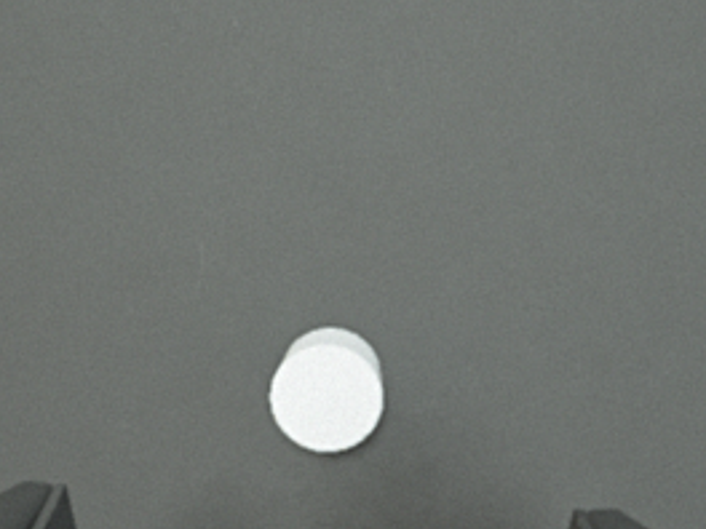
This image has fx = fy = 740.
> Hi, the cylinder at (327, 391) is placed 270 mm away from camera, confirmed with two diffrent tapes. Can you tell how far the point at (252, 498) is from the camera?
311 mm.
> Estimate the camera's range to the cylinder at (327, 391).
270 mm.
